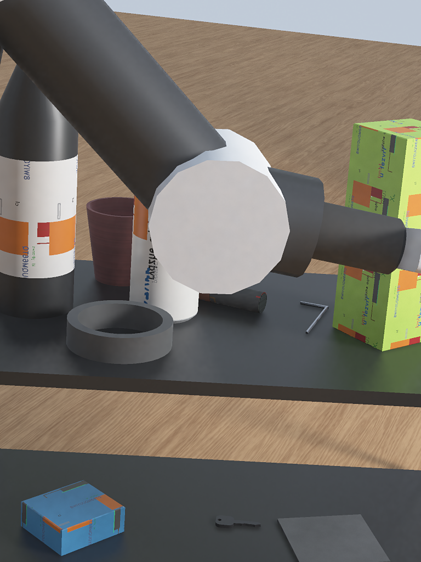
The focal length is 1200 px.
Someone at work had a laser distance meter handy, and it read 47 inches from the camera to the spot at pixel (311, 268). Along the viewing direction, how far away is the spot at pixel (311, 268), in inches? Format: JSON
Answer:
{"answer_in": 47}
